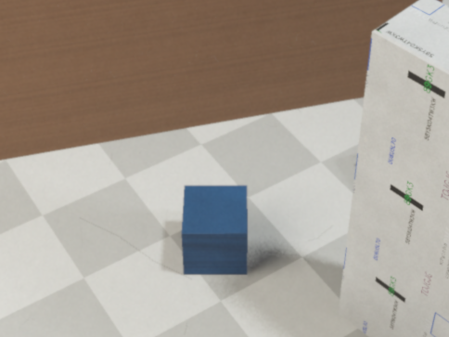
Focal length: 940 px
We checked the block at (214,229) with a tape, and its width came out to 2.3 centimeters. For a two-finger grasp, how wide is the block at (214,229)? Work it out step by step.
Real size = 2.3 cm (your figure)
So the width is 2.3 cm.
